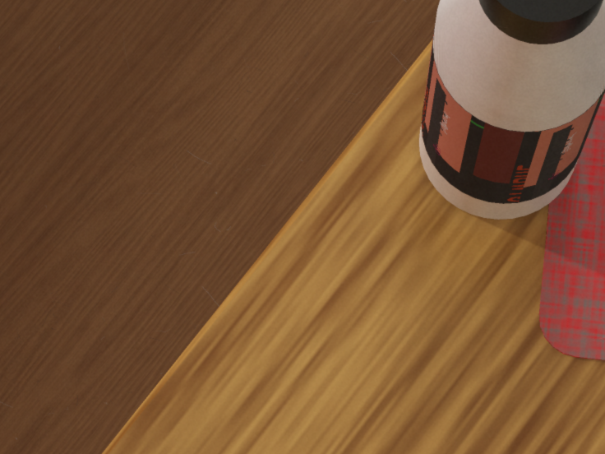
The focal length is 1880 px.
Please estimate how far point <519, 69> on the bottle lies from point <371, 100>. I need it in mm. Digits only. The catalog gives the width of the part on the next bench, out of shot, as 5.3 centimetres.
818
